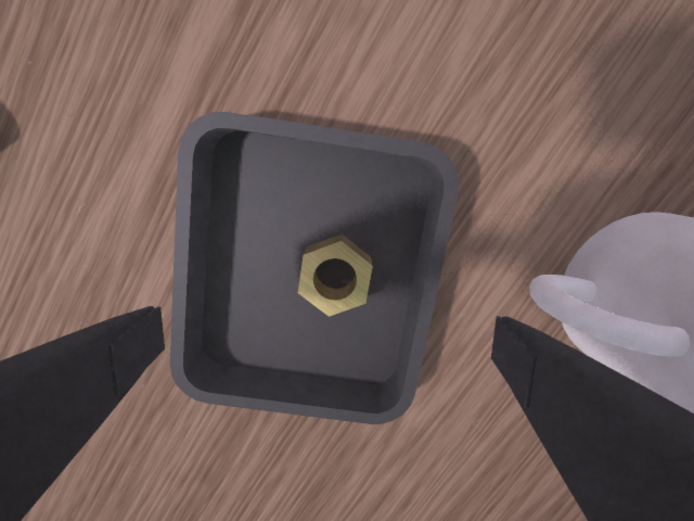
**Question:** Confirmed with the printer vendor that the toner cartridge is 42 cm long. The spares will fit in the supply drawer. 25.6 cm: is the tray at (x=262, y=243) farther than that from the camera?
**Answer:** No.

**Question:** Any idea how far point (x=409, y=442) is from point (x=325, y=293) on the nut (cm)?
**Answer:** ~10.7 cm.

